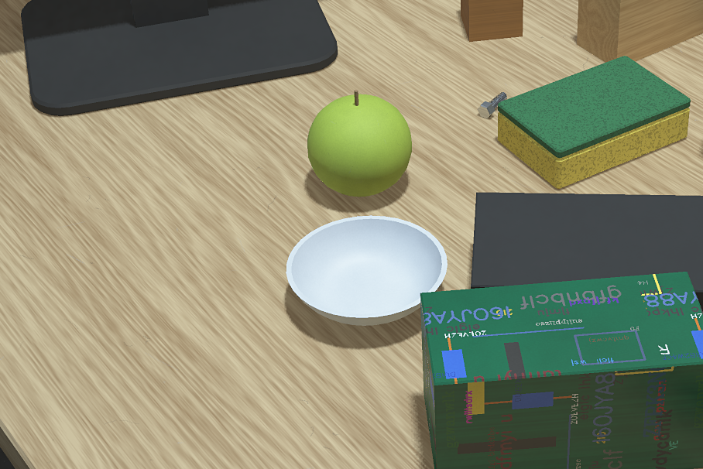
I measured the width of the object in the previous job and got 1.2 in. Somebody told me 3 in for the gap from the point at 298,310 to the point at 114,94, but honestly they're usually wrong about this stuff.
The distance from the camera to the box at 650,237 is 32 in.
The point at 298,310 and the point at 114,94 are 10 in apart.
